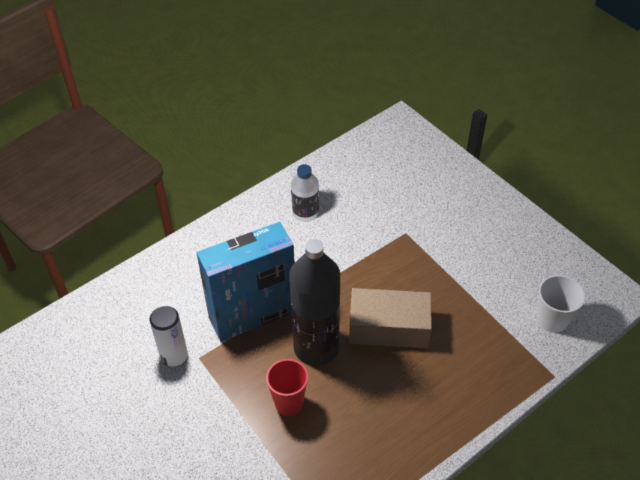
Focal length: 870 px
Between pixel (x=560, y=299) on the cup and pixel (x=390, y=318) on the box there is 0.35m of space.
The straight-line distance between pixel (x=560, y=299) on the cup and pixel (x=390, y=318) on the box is 0.35m.
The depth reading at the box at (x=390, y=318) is 1.64m.
